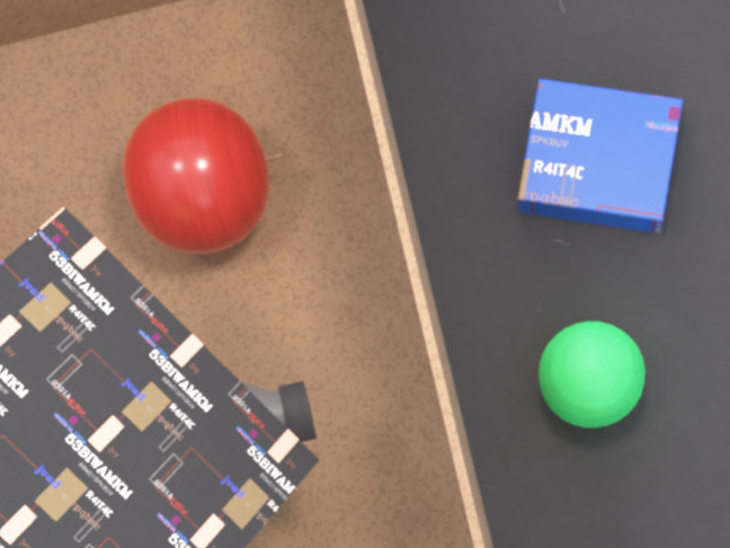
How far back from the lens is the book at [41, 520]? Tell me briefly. The camera is 82.7 centimeters from the book at [41, 520].
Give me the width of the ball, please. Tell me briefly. Maybe 5.5 centimeters.
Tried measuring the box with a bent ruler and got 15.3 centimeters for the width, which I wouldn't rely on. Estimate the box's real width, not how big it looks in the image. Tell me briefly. Maybe 7.9 centimeters.
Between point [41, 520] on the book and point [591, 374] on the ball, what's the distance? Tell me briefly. Just about 31.2 centimeters.
